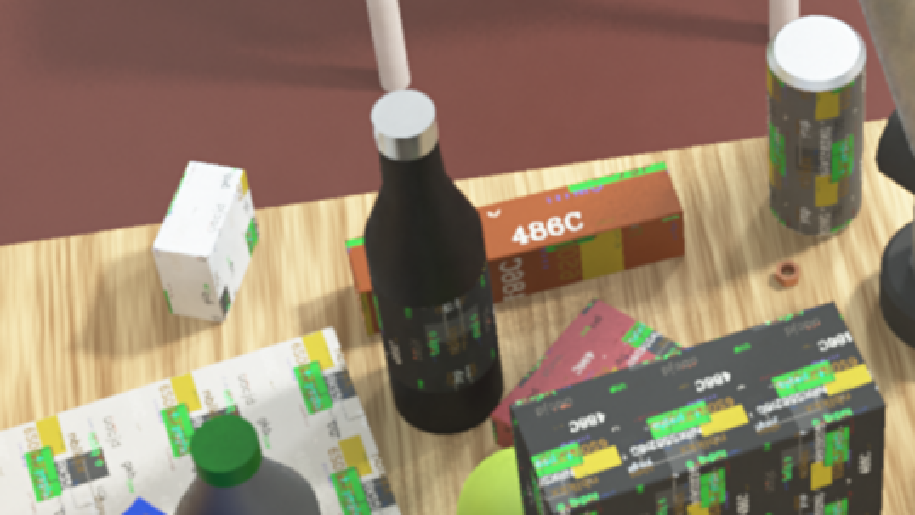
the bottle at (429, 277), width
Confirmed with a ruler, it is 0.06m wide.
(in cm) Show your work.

Physical size ~ 6.0 cm (given)
No estimate is needed, so the answer is 6.0 cm.
